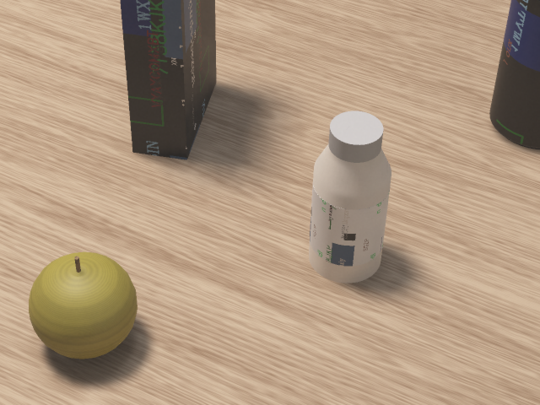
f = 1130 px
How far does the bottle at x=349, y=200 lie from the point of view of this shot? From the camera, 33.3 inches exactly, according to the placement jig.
33.3 inches
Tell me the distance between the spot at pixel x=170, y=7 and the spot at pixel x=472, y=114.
12.8 inches
